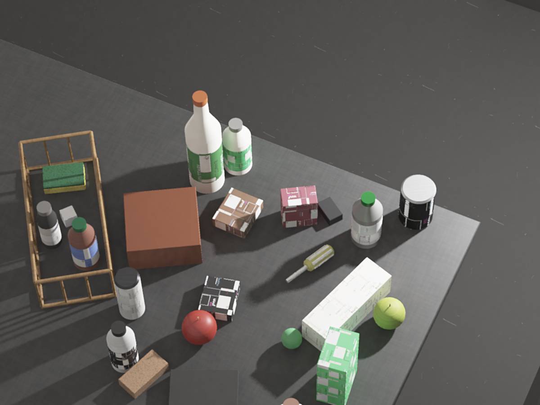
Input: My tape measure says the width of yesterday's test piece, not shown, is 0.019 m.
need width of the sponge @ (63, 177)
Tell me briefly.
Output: Something like 0.06 m.
